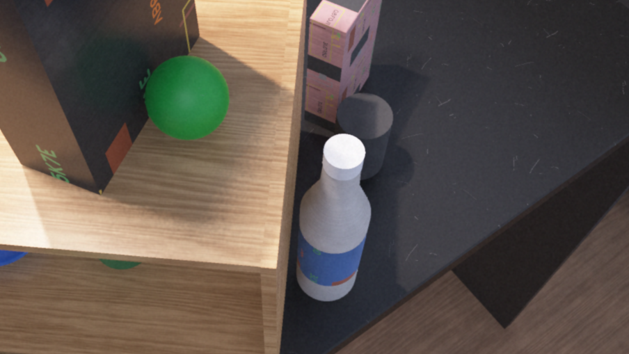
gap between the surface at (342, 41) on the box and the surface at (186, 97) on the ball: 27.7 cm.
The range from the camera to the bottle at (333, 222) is 57.4 cm.
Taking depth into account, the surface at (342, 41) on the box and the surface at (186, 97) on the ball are 27.7 cm apart.
